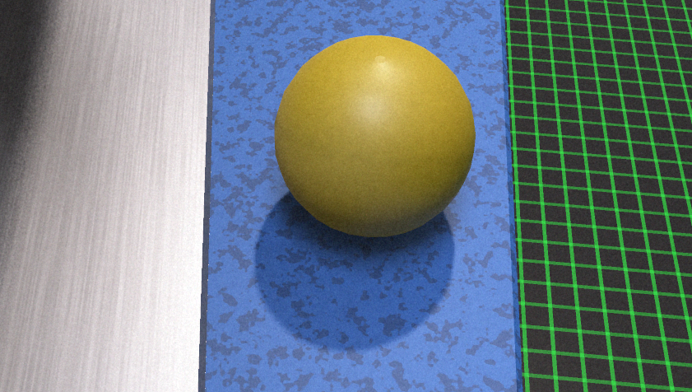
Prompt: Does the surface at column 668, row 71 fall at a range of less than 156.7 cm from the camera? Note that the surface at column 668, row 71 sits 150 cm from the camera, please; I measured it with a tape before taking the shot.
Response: yes

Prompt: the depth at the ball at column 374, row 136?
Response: 21.2 cm

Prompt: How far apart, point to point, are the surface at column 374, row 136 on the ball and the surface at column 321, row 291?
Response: 4.9 cm

